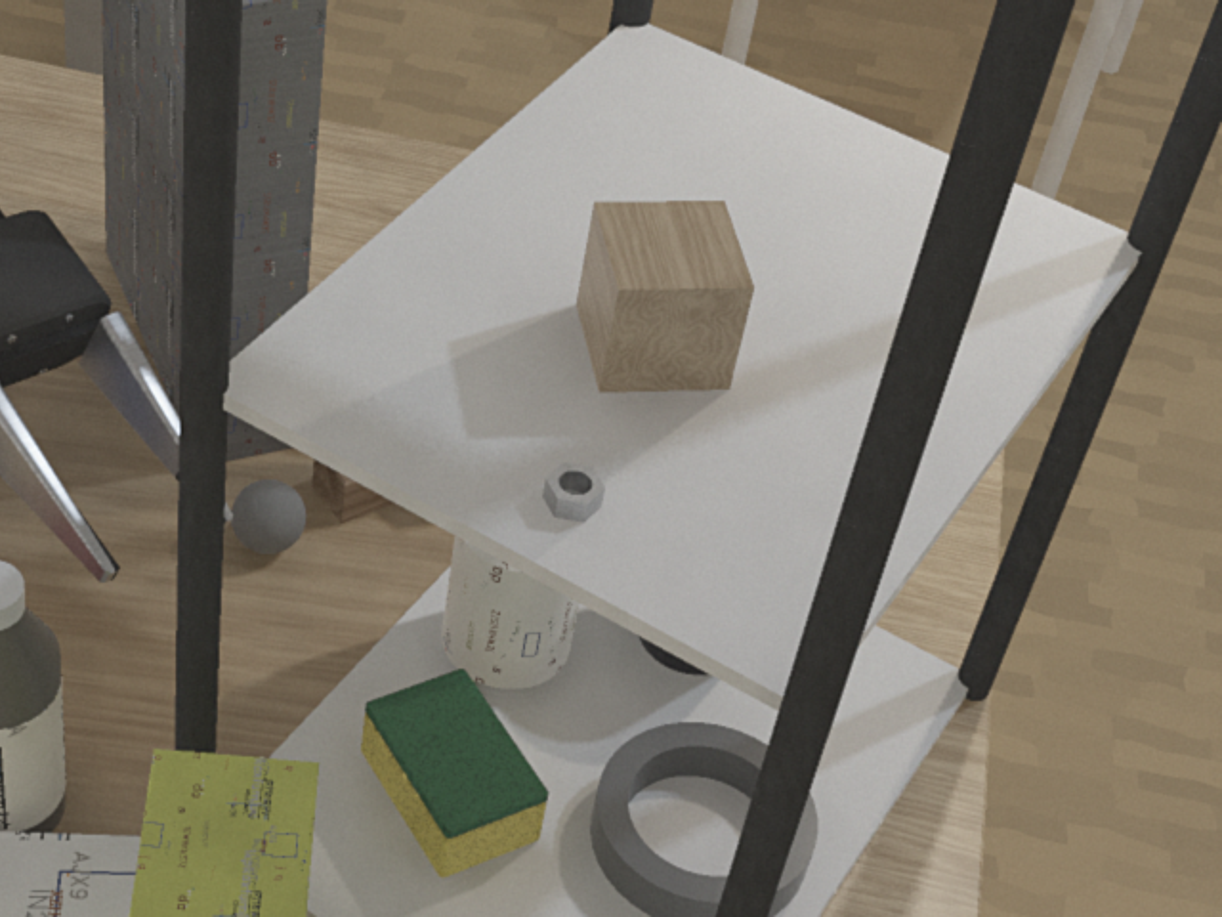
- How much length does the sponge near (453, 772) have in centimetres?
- Probably 9.2 cm.
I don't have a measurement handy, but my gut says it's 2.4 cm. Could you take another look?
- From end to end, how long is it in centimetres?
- It's 9.2 cm long.
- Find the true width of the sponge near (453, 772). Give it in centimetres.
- Maybe 6.3 cm.
